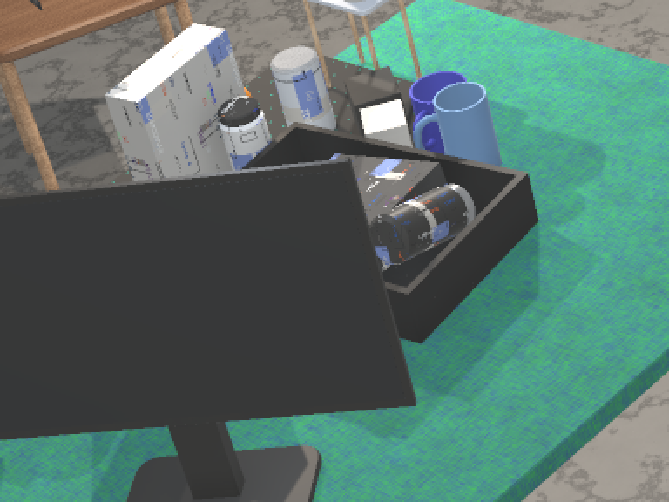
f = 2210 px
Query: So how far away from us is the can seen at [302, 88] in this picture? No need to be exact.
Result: 10 feet
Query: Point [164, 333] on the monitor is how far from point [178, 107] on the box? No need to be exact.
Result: 2 feet
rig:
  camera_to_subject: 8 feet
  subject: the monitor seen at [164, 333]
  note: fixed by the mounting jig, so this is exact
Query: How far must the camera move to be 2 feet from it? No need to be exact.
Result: 6 feet
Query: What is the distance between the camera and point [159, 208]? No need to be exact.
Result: 8 feet
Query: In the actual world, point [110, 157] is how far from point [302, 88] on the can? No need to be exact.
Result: 7 feet
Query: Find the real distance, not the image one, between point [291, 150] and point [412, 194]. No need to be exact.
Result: 1 foot
